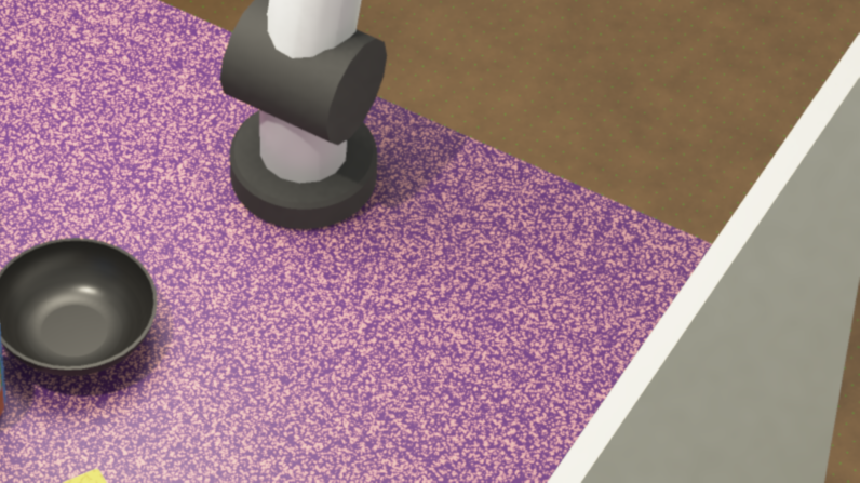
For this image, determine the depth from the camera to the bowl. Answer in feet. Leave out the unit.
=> 10.5
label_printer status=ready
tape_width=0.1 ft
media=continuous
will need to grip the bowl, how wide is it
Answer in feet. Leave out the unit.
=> 0.5
